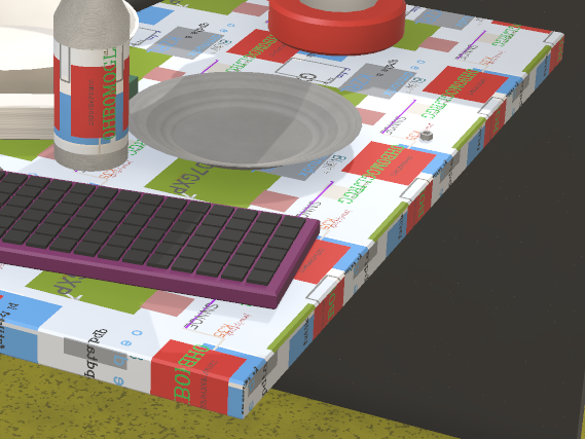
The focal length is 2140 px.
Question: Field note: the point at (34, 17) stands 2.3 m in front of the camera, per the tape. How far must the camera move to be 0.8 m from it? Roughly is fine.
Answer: 1.5 m

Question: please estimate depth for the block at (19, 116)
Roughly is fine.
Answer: 2 m

